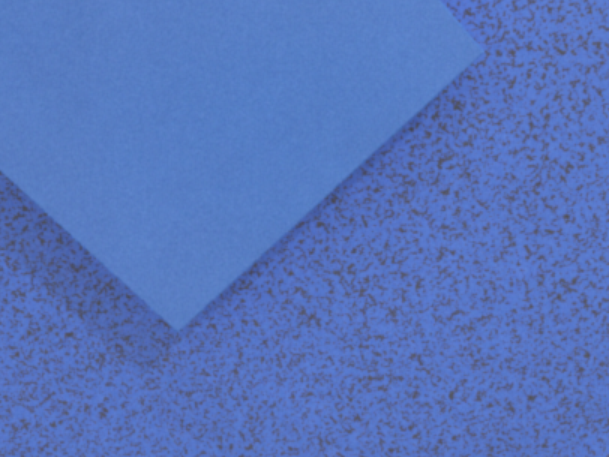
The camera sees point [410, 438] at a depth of 35 centimeters.
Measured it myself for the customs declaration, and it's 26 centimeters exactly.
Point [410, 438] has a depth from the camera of 26 centimeters.
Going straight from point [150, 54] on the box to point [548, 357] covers 19 centimeters.
